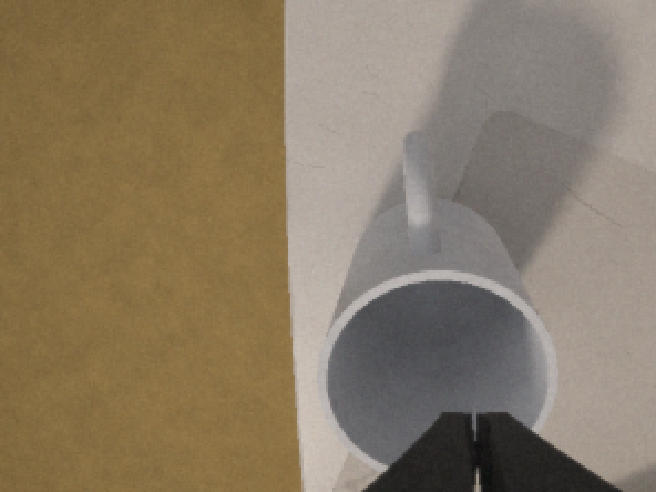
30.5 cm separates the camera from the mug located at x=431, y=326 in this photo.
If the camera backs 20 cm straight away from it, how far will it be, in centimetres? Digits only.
50.5
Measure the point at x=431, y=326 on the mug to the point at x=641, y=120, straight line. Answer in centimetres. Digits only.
14.1
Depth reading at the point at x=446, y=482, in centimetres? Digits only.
9.8
